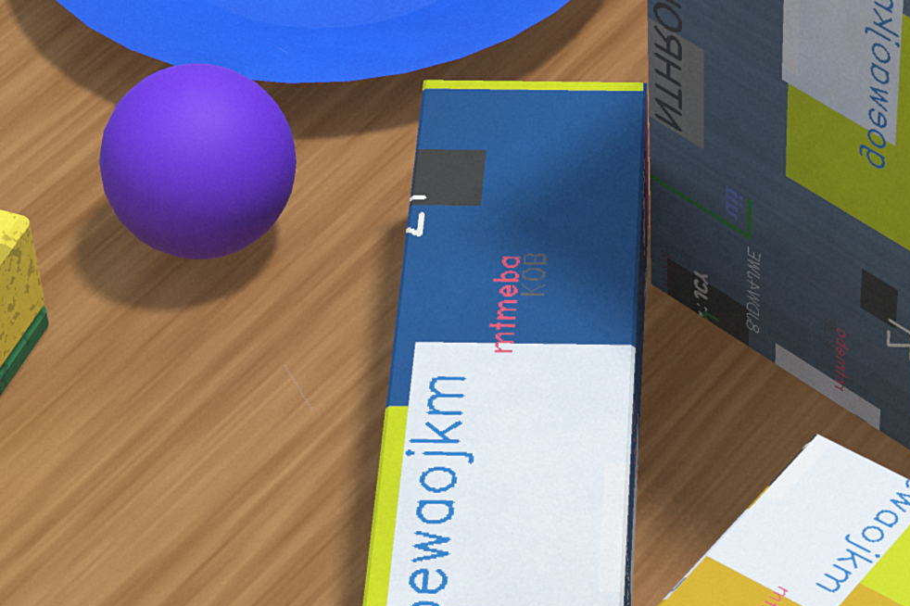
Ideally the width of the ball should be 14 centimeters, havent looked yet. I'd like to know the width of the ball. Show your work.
Depth: about 75.7 cm
Edges: (110, 117), (285, 205)
Size in the image = sqrt((285 - 110)^2 + (205 - 117)^2) = 196 px
Focal length: about 3400 px
Actual size = depth * size in the image / focal length = 75.7 * 196 / 3400 = 4.4 cm
